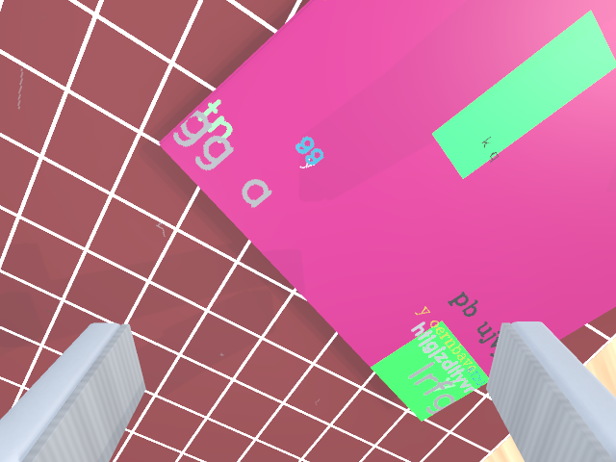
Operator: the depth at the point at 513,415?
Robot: Its depth is about 8 centimeters.
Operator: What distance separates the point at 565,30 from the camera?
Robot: Depth: 11.9 centimeters.
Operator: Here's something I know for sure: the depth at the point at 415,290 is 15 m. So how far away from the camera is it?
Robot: That 15 m doesn't fit this picture. I'd estimate 15.1 centimeters.
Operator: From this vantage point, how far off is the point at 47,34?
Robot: The depth is 13 centimeters.
